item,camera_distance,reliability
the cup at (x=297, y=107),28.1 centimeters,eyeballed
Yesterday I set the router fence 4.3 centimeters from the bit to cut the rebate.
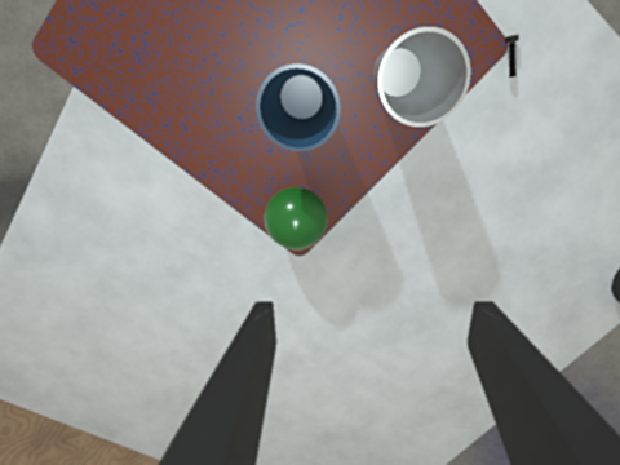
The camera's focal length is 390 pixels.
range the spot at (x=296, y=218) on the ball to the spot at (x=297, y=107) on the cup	11.8 centimeters
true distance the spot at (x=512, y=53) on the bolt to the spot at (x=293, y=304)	38.4 centimeters
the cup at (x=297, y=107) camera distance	41.1 centimeters
